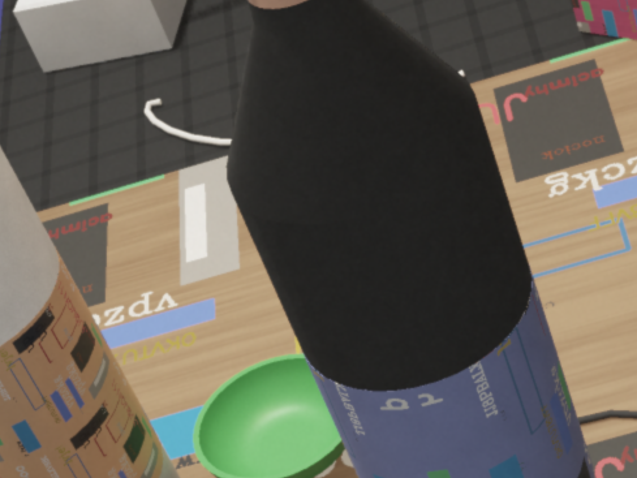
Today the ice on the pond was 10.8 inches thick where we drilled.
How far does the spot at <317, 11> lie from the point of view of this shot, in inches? approximately 22.8 inches
